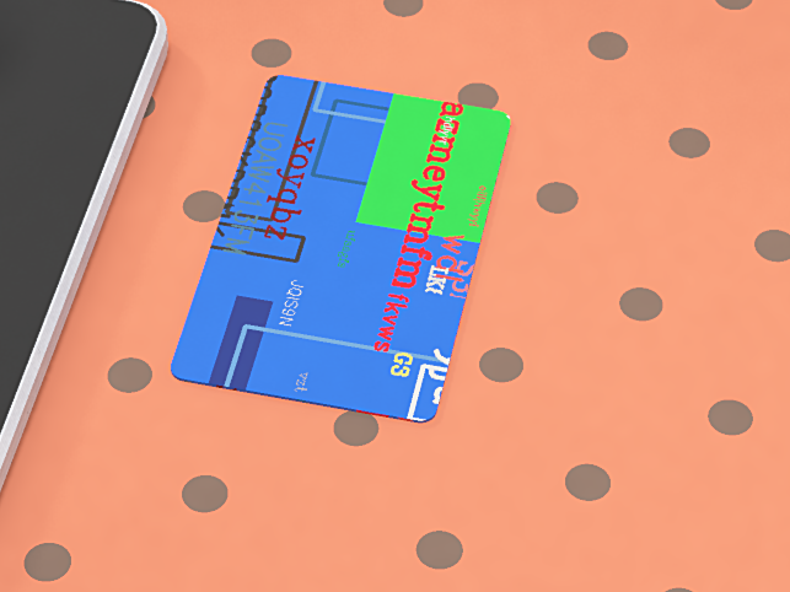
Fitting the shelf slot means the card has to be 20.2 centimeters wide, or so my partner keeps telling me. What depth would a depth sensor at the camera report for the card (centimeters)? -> 57.2 centimeters
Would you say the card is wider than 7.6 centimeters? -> No
